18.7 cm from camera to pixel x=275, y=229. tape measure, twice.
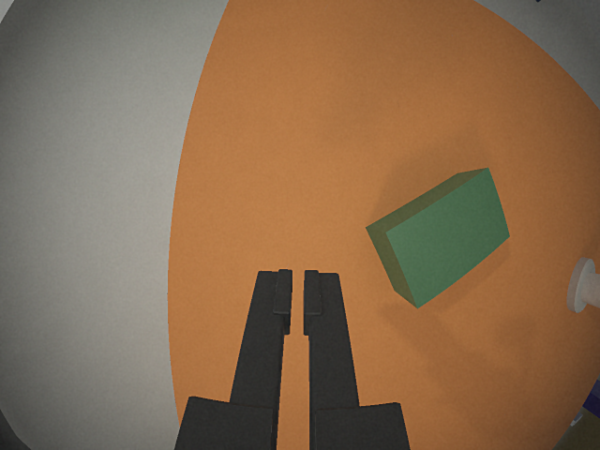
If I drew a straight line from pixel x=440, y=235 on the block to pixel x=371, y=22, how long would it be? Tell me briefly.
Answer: 20.7 cm
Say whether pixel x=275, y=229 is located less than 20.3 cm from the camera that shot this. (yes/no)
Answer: Yes
